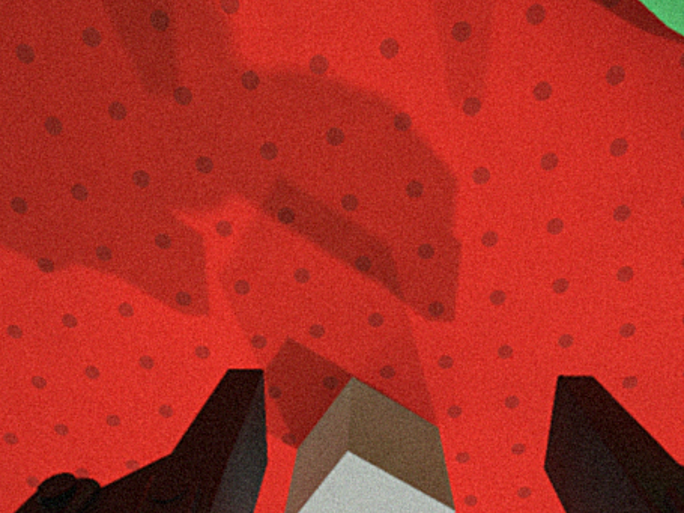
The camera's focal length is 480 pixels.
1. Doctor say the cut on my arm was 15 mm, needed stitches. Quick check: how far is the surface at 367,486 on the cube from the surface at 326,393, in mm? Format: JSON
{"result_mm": 35}
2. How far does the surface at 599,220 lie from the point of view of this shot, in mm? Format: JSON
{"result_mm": 127}
